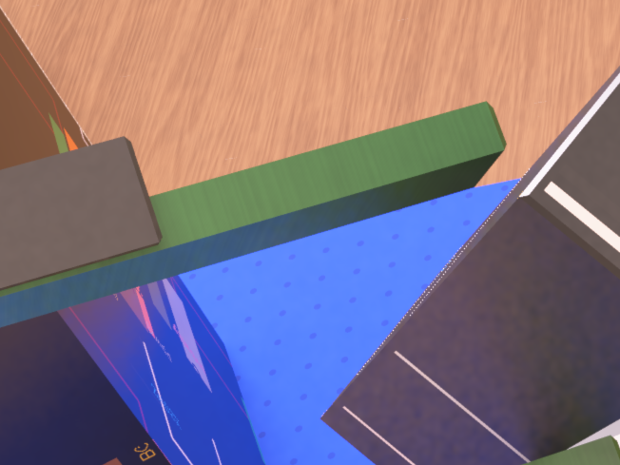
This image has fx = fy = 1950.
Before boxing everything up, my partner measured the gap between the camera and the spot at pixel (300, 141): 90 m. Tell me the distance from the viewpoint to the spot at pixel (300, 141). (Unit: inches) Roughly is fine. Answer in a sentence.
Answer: About 90 inches, going by the photo. Is 90 m a typo?
